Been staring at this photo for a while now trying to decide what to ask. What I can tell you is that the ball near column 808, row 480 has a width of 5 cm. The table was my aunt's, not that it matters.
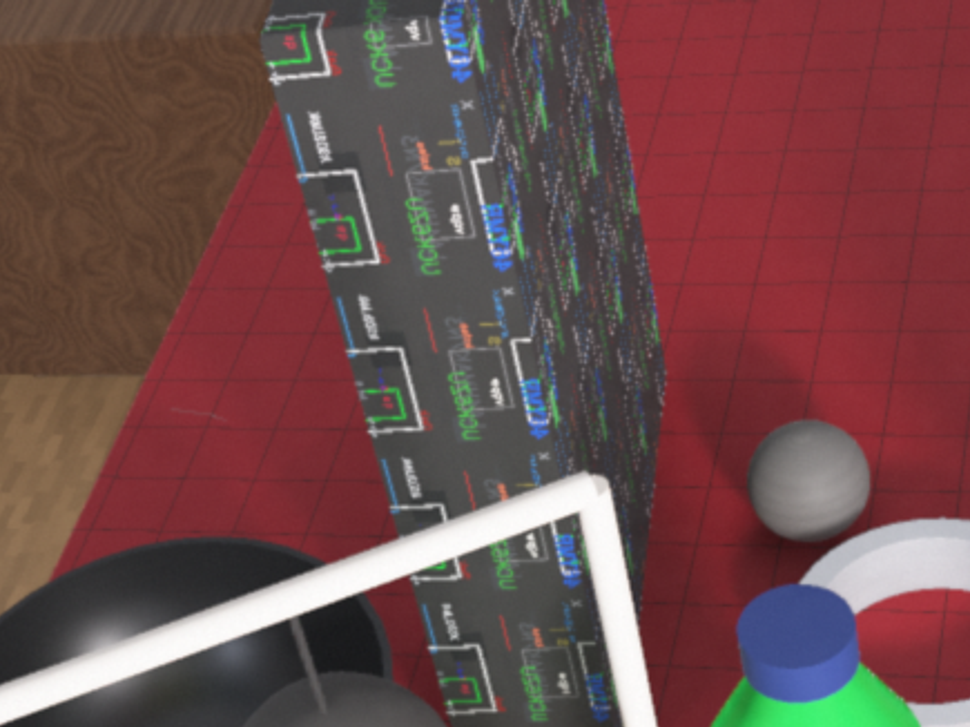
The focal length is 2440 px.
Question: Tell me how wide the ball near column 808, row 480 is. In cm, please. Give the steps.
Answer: Actual size = 5.0 cm (your figure)
No estimate is needed, so the answer is 5.0 cm.
